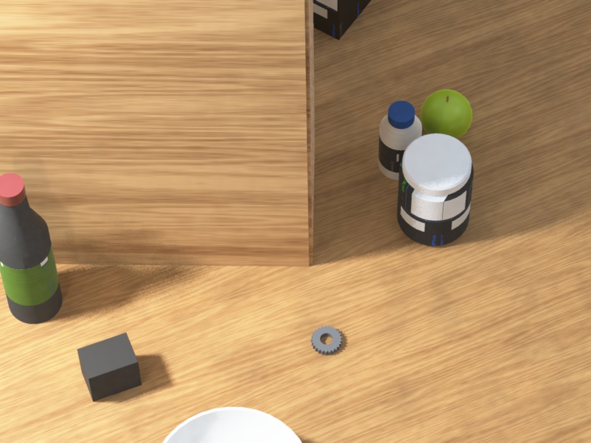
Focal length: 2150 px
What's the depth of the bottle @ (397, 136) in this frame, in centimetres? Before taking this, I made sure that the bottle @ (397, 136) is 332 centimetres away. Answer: 332
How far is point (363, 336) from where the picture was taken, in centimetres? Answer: 325
